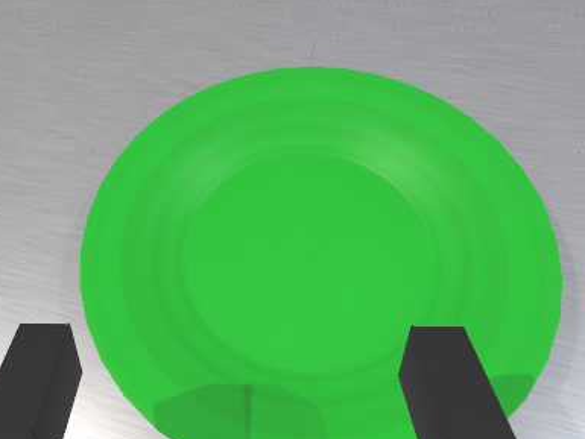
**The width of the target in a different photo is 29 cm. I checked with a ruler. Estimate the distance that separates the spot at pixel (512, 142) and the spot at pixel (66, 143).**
~21.4 cm

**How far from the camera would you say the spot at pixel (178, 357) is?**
~18.6 cm

